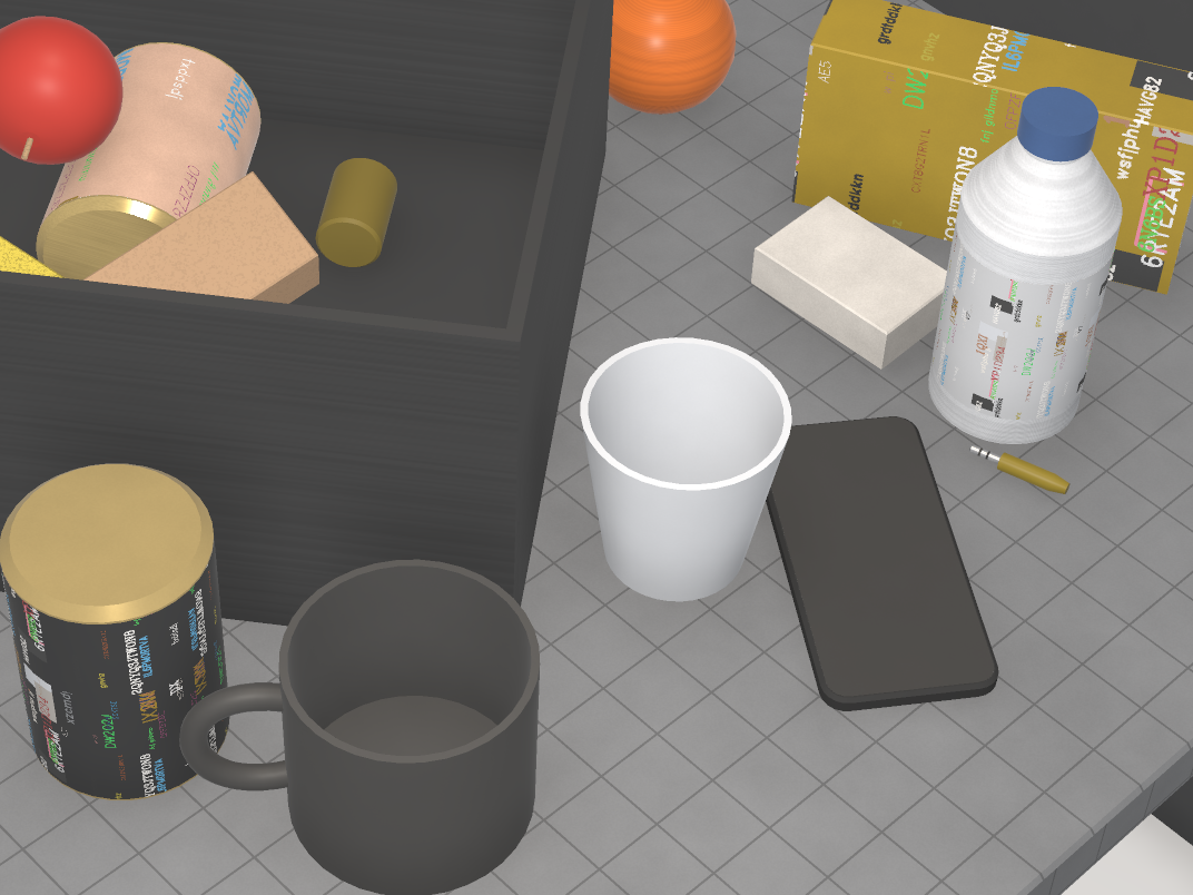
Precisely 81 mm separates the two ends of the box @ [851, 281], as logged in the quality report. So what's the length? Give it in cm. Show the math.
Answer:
Real span ≈ 8.1 cm (as stated)
Answer: 8.1 cm
